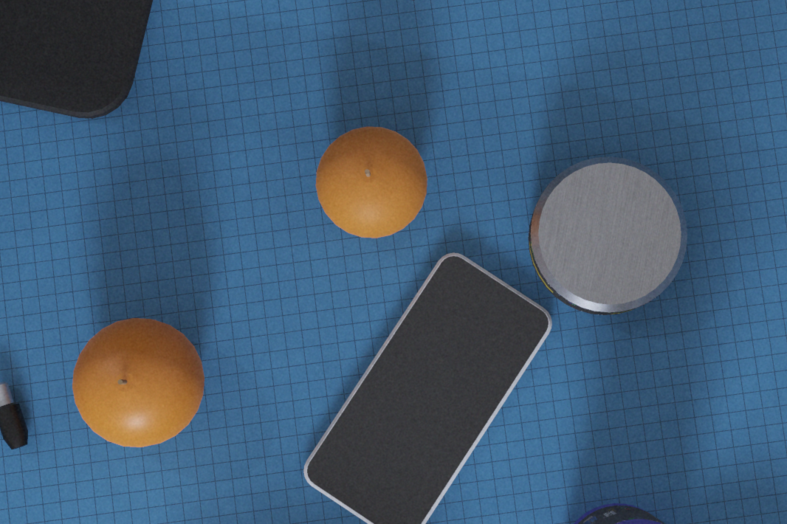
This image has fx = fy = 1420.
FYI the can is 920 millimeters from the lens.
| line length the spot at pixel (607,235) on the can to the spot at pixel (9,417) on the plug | 411 millimeters |
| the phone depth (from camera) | 942 millimeters |
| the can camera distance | 920 millimeters |
